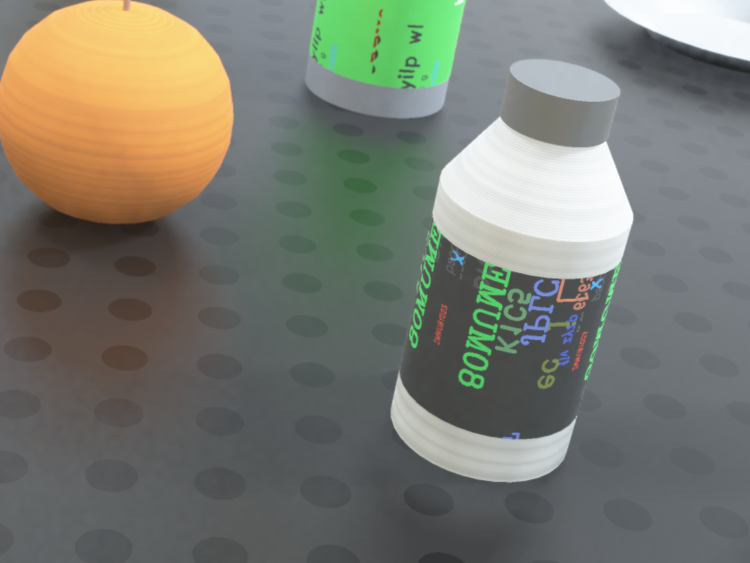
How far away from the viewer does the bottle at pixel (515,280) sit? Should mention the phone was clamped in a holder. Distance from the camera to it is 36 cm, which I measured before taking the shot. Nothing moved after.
36 cm.

